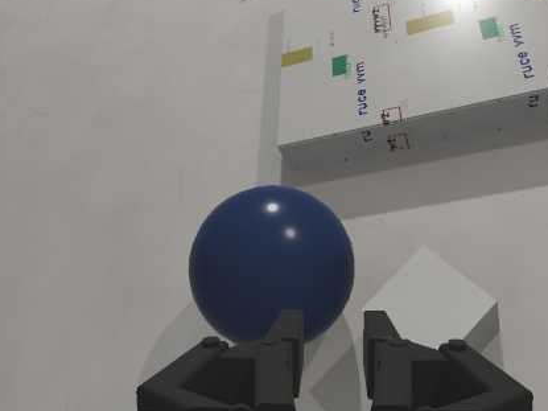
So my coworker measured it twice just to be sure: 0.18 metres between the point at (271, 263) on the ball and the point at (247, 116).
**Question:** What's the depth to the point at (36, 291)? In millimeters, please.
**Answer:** ~355 millimeters

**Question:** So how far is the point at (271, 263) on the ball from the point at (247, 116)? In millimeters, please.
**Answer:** 180 millimeters

